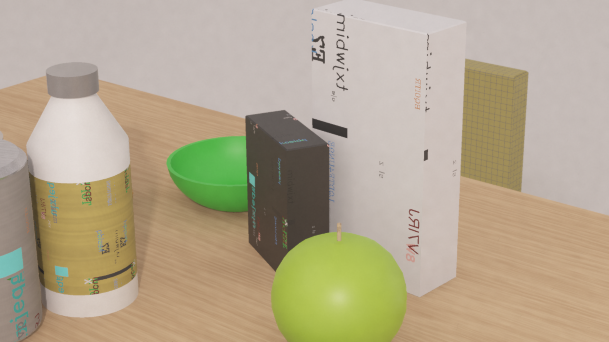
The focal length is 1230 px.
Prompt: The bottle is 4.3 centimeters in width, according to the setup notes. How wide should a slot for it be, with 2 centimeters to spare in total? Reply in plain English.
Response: That comes to 6.3 centimeters.

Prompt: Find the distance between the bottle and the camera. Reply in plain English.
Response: The camera sees the bottle at a depth of 51.9 centimeters.

